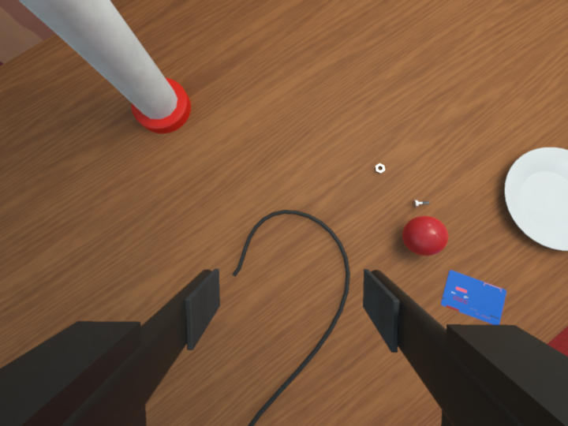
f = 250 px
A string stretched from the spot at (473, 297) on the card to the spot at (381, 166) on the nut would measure 24 centimetres.
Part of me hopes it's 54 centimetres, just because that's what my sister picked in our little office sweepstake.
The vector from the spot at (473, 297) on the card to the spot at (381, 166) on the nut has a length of 24 centimetres.
